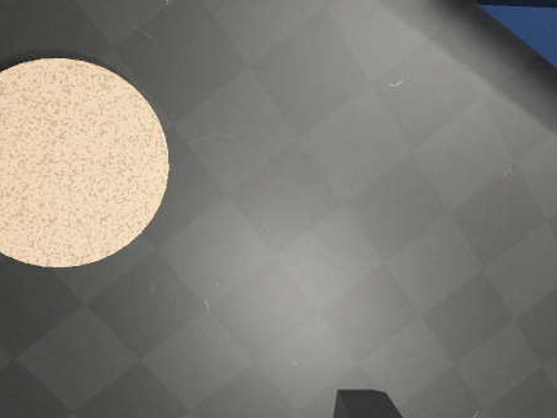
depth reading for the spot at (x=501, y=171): 31.9 cm
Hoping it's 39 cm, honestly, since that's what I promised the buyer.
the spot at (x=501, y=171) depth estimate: 31.9 cm
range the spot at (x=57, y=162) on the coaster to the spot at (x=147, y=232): 5.2 cm
